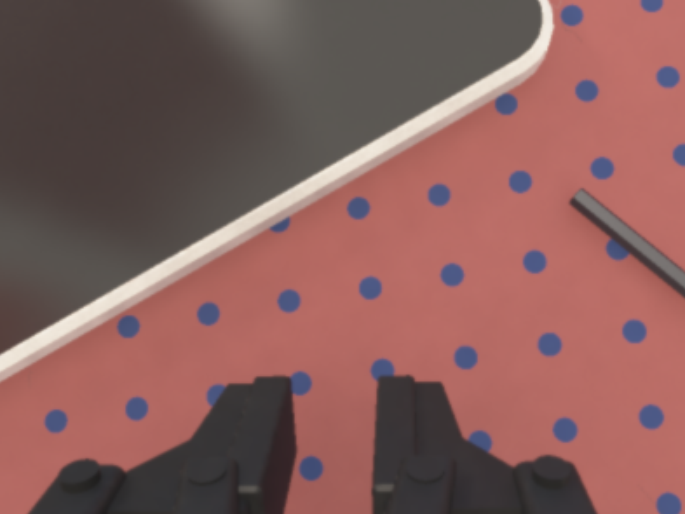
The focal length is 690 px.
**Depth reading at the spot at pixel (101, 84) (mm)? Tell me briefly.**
In camera coordinates, the spot at pixel (101, 84) has a depth of 130 mm.

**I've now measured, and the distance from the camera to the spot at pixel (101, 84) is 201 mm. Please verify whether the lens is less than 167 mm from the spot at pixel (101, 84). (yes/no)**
No.

